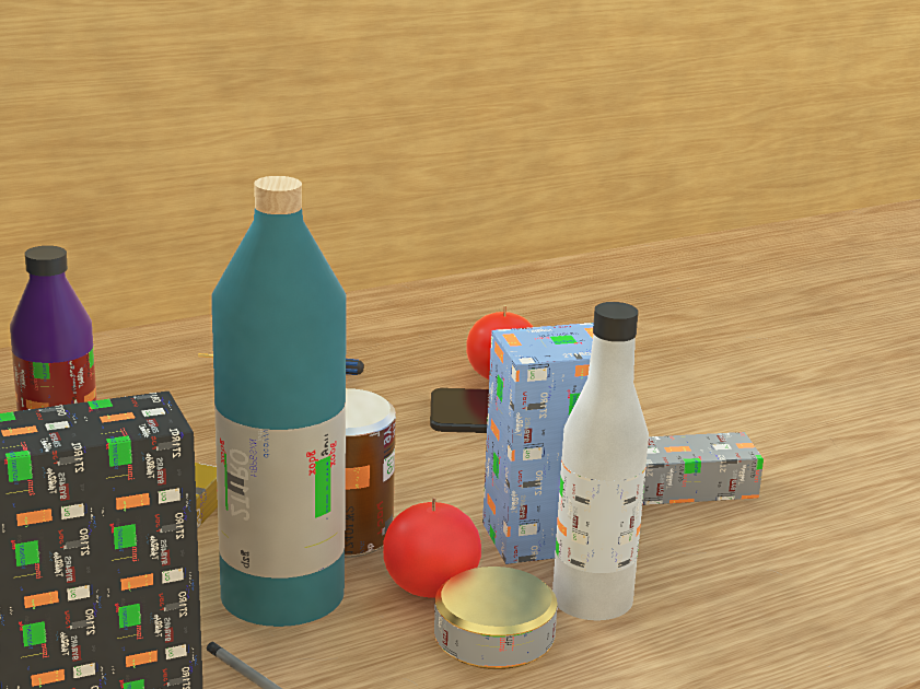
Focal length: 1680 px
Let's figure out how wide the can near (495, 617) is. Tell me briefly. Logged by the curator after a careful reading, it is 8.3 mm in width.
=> It looks closer to 8.3 centimeters, so I'd double-check that 8.3 mm.
